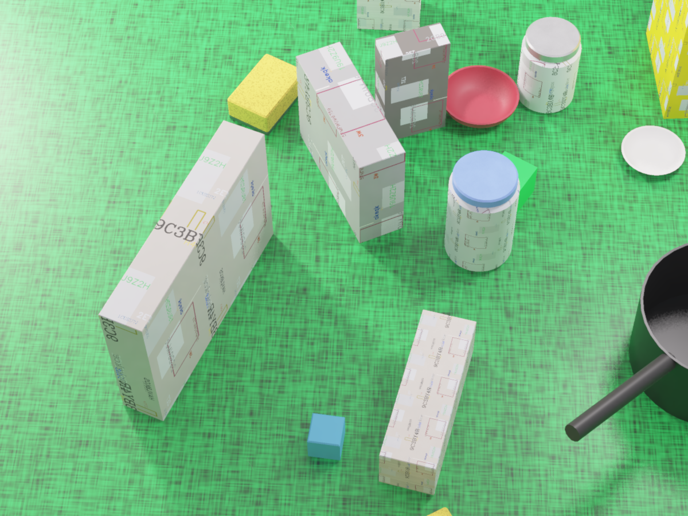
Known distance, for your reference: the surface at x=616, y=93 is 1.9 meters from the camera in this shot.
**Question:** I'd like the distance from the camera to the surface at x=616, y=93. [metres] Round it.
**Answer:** 1.9 meters

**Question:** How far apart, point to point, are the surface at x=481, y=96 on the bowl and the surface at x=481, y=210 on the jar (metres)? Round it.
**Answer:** 0.3 meters

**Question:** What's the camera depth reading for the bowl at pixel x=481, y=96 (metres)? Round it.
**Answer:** 1.9 meters

